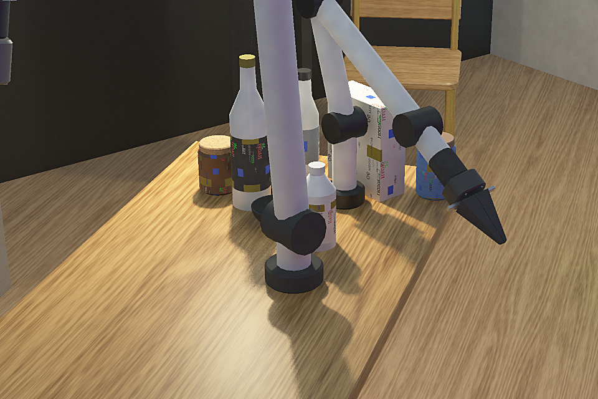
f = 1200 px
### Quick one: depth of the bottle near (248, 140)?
about 228 centimeters

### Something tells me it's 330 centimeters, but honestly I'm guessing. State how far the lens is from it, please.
about 228 centimeters

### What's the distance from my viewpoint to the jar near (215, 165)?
about 237 centimeters

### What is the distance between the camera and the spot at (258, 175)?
about 231 centimeters

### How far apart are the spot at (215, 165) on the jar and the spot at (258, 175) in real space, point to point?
about 11 centimeters

